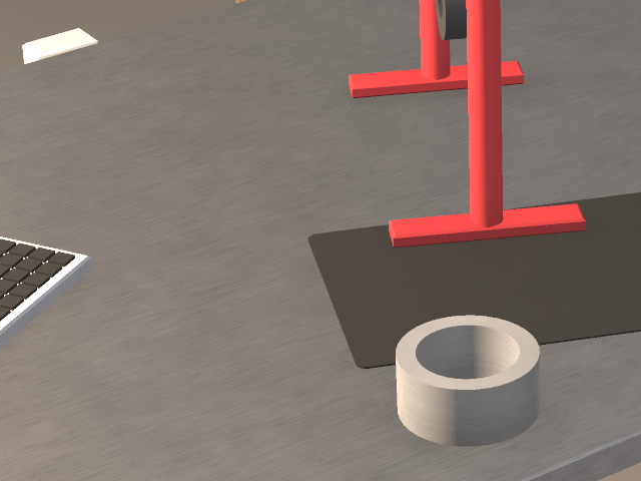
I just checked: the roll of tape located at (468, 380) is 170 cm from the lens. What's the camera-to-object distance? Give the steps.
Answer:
Distance from the camera = 170.0 cm (given)
No estimate is needed, so the answer is 170.0 cm.
